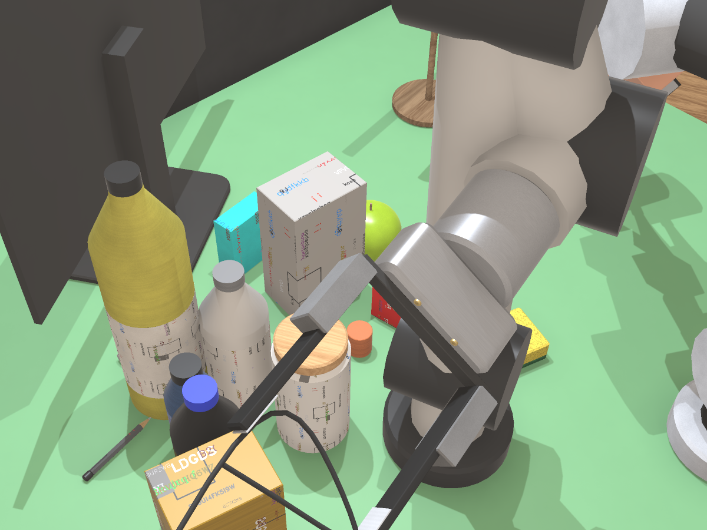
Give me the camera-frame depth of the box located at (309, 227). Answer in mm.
approx. 953 mm
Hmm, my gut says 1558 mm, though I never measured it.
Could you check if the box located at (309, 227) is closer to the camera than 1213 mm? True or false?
true
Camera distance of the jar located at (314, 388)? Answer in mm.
approx. 848 mm
